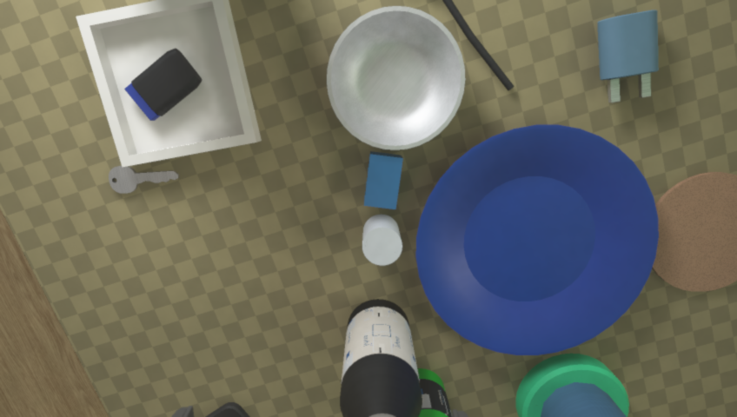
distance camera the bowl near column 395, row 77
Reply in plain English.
Maybe 327 mm.
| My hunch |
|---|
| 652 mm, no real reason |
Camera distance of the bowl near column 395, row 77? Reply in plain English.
Maybe 327 mm.
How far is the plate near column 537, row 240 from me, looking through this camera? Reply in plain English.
354 mm, roughly.
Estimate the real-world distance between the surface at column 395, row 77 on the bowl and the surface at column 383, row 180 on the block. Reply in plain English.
approx 76 mm
